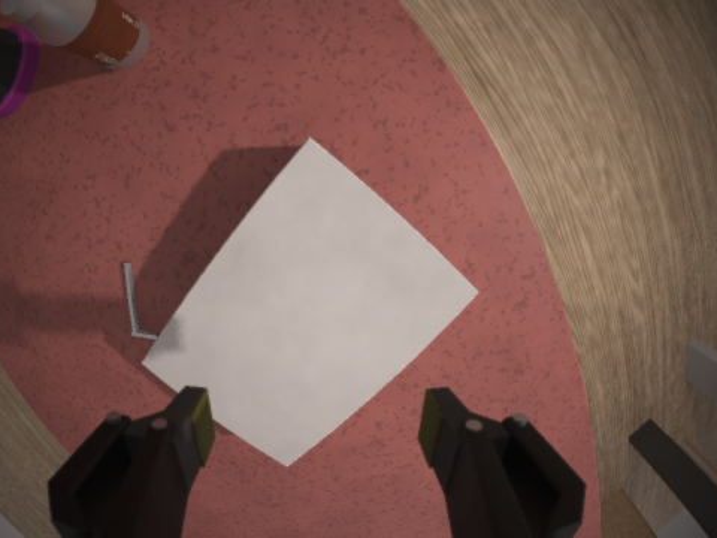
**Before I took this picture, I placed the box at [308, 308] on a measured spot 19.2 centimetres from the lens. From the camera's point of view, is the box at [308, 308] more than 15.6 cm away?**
yes

